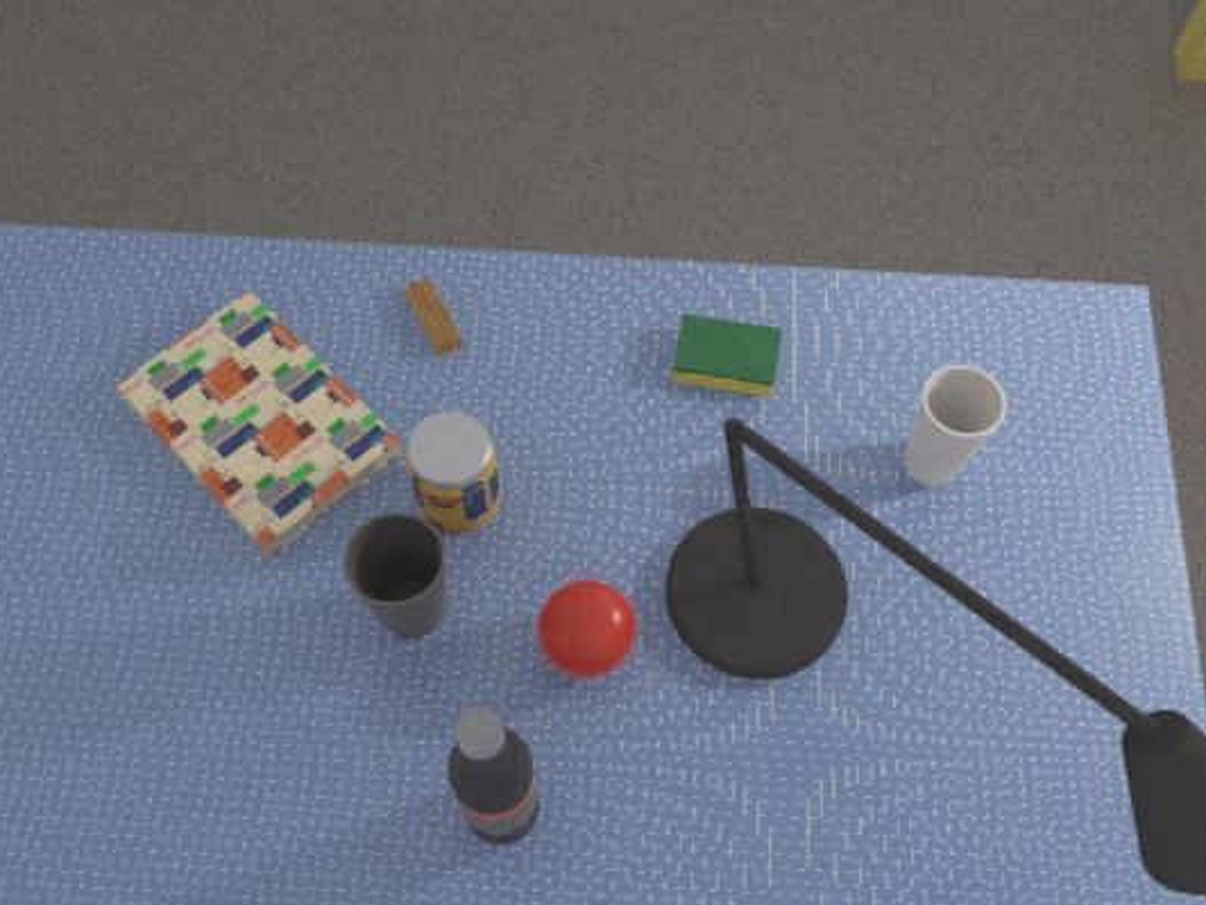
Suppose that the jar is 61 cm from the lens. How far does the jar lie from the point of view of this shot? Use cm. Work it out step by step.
Distance from the camera ≈ 61.0 cm (as stated)
There's nothing to calculate: the depth is 61.0 cm.
